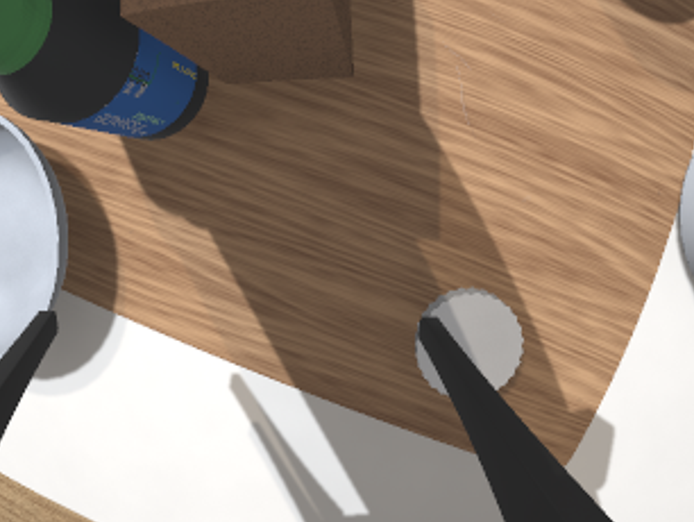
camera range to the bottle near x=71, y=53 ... 12cm.
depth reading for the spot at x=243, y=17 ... 12.4cm.
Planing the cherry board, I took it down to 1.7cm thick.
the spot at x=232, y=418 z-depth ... 22.7cm.
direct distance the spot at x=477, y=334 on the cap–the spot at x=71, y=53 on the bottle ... 17.2cm.
